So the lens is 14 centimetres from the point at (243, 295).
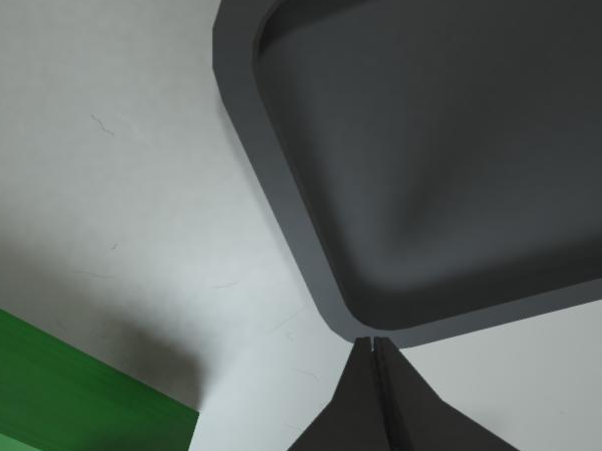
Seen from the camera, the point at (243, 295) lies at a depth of 14 centimetres.
